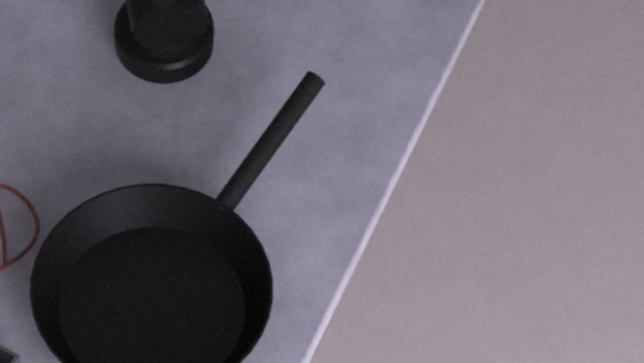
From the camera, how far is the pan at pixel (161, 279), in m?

3.5 meters

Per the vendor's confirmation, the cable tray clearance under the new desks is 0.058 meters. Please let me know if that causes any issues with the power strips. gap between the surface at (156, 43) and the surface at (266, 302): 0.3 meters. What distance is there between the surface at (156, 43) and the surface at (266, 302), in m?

0.3 meters

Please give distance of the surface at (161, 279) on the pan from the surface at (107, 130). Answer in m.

0.2 meters

